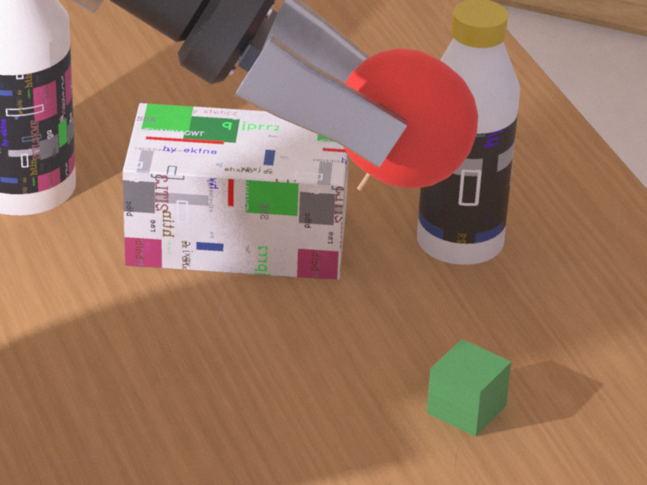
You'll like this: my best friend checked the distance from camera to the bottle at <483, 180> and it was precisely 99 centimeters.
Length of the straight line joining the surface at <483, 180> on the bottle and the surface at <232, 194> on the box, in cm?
11.5 centimeters
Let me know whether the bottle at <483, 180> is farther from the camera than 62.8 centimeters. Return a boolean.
True
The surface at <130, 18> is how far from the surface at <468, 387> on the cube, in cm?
37.2 centimeters
